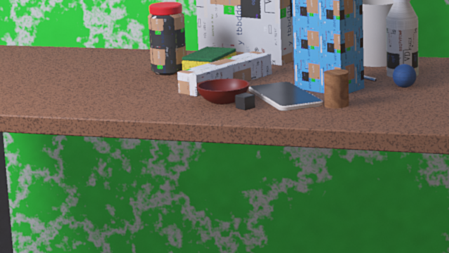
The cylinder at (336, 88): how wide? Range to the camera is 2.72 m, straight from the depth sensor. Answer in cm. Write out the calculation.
Depth = 272.0 cm (given)
Endpoints: (324, 88), (348, 88)
Size in pixels = 348 - 324 = 24 px
Focal length: about 1300 px
Real size = depth * size in pixels / focal length = 272.0 * 24 / 1300 = 5.0 cm
